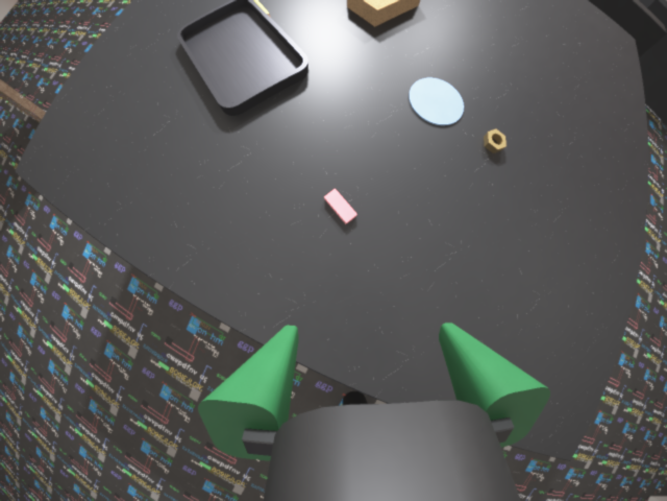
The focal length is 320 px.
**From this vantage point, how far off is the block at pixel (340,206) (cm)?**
42.1 centimeters

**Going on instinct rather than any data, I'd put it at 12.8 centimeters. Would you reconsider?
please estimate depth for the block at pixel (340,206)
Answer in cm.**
42.1 centimeters

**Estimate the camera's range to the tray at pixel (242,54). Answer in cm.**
46.3 centimeters

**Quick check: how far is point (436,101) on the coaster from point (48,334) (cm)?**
182.4 centimeters

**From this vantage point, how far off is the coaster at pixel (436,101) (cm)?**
45.2 centimeters

